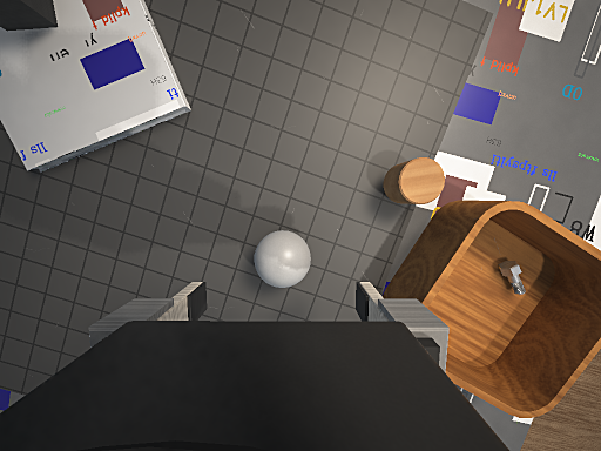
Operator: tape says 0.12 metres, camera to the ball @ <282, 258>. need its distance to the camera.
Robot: 0.12 metres
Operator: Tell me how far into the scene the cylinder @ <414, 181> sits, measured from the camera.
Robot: 0.125 metres
